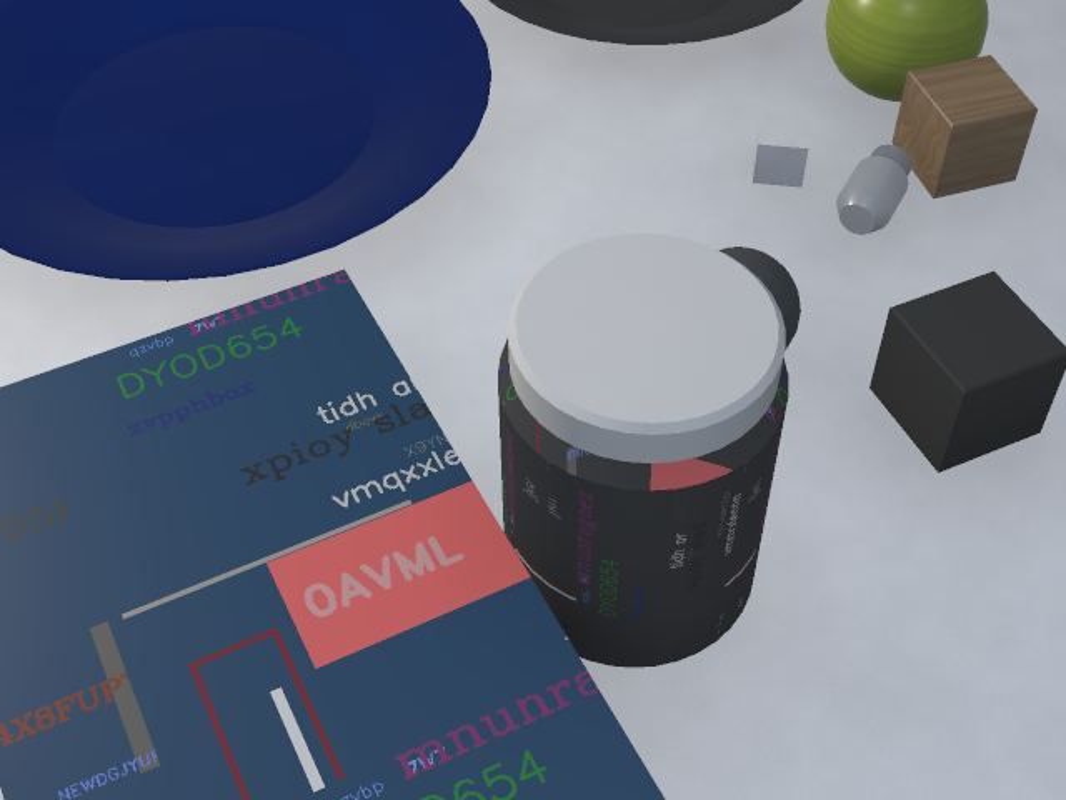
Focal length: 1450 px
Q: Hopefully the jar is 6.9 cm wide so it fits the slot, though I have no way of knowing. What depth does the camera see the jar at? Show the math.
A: Physical size: about 7.2 cm
Opposite edges: (502, 450), (777, 450)
Size in the image = 777 - 502 = 275 px
Depth = focal length * physical size / size in the image = 1450 * 7.2 / 275 = 38.0 cm
